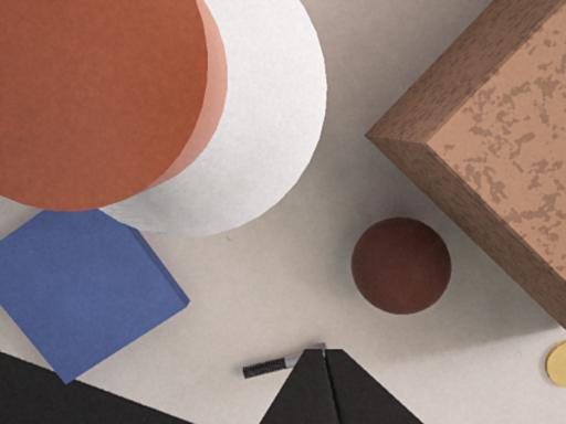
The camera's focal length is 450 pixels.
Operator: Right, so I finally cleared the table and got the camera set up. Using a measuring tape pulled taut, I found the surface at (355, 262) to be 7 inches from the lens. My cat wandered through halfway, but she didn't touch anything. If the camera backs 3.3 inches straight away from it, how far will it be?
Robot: 10.3 inches.
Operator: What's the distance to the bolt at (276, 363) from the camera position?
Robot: Roughly 8.2 inches.
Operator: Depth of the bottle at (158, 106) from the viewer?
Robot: Roughly 1.7 inches.
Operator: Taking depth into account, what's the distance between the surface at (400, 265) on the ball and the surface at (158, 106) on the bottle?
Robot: Roughly 5.3 inches.
